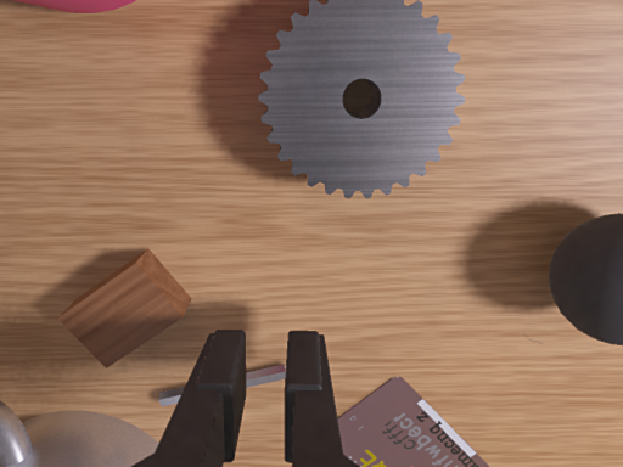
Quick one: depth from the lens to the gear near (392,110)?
5.2 inches

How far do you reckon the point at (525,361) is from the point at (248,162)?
4.8 inches

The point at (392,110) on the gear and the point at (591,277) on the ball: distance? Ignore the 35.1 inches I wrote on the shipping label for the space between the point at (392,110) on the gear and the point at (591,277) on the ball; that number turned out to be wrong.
2.9 inches

